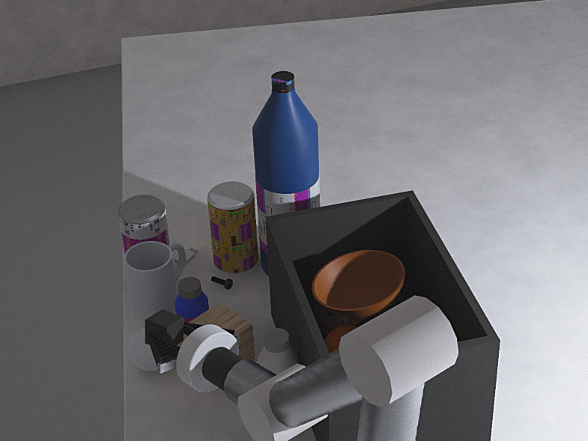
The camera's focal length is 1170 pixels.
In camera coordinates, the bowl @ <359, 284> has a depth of 151 centimetres.
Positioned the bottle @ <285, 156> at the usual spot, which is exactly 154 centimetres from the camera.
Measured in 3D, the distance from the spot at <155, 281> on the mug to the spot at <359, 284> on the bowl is 28 centimetres.
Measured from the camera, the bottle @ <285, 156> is 154 centimetres away.
